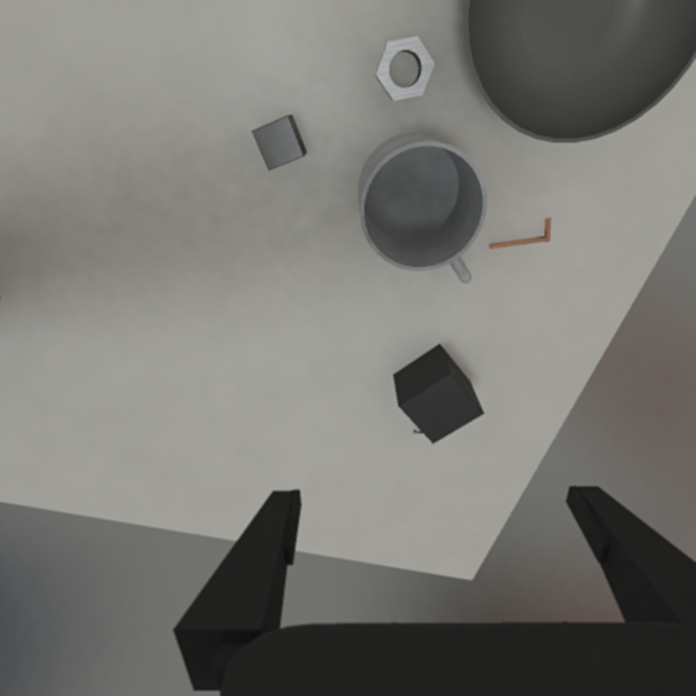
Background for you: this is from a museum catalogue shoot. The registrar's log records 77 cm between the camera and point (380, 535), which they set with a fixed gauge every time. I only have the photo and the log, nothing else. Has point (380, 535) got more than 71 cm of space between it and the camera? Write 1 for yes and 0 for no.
1

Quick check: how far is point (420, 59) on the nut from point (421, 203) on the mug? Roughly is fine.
14 cm

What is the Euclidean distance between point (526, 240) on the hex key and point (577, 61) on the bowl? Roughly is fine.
18 cm

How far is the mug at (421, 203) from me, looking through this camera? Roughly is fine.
51 cm

